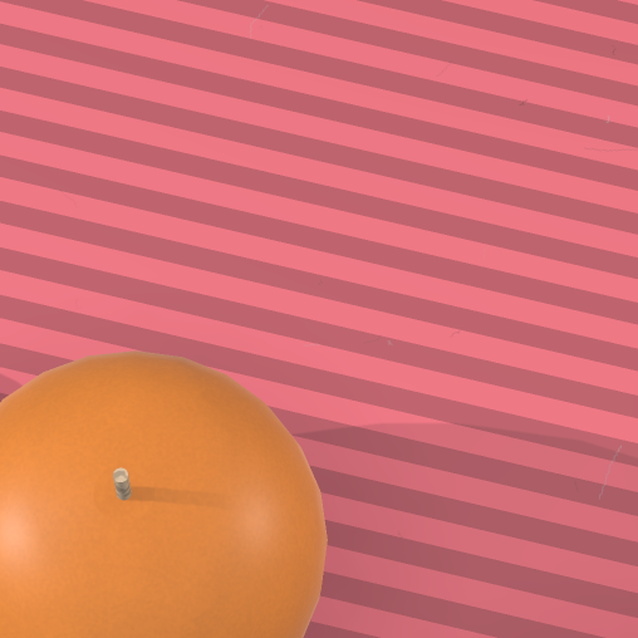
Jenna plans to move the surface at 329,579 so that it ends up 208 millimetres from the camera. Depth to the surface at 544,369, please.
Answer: 381 millimetres.
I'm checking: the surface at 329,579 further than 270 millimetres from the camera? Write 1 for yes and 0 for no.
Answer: 1
